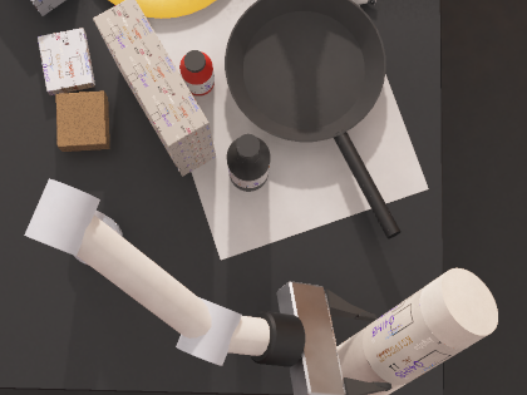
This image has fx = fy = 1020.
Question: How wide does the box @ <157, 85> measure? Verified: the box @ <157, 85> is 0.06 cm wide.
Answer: I think there's been a mix-up: it looks like 0.06 m, not 0.06 cm.

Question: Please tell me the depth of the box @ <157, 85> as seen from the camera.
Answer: 1.28 m

